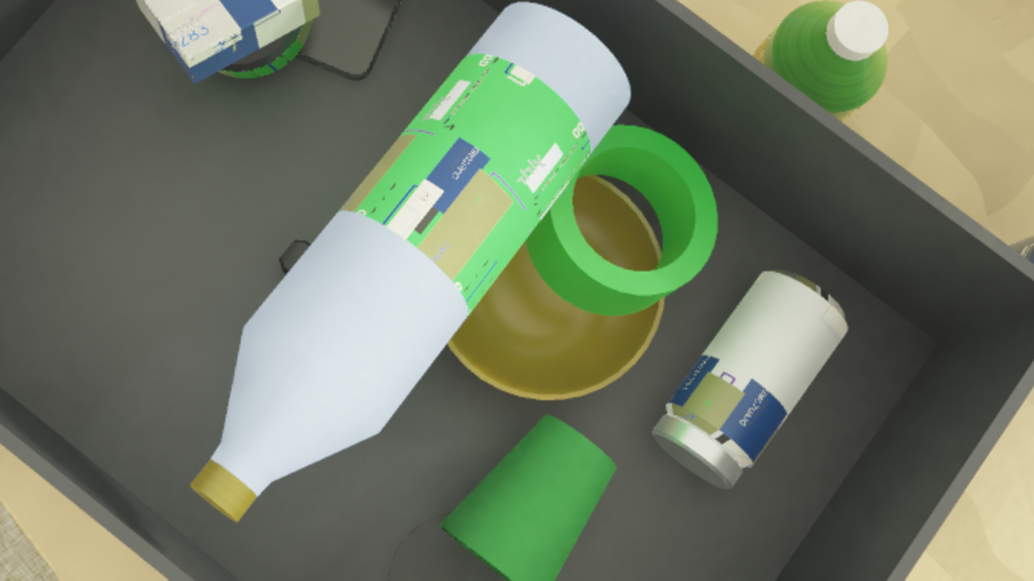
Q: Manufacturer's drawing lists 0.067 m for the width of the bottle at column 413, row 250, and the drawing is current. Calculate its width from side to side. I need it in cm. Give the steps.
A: Real span ≈ 6.7 cm (given)
Answer: 6.7 cm
